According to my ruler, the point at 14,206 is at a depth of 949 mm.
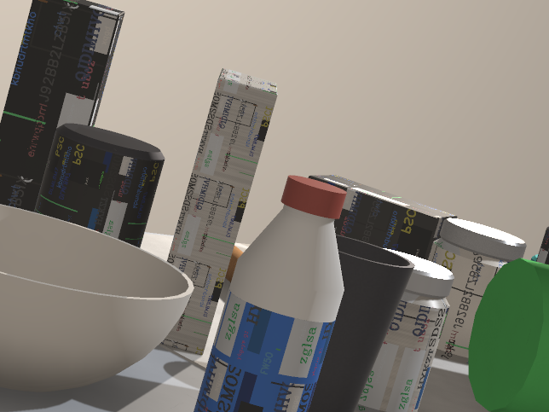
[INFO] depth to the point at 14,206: 949 mm
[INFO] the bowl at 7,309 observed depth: 645 mm
